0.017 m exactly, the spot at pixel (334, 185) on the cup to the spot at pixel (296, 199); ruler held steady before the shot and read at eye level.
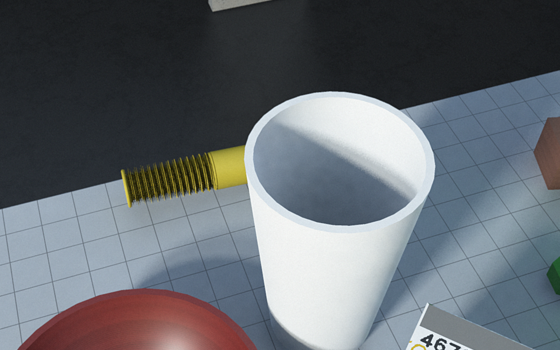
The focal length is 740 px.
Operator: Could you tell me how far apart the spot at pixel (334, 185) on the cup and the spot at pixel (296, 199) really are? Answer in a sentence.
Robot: I get 0.017 m.
